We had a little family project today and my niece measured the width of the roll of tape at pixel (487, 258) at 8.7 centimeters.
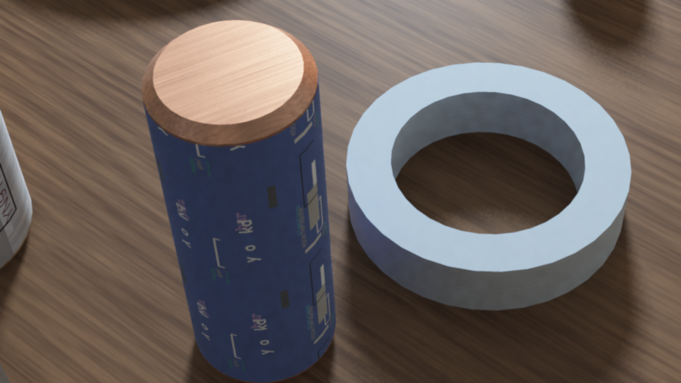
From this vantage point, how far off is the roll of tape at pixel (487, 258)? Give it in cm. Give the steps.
Real span: about 8.7 cm, as given
Opposite edges: (346, 166), (625, 206)
Span in pixels = sqrt((625 - 346)^2 + (206 - 166)^2) = 282 px
Focal length: about 1260 px
Depth = focal length * real span / span in pixels = 1260 * 8.7 / 282 = 38.9 cm
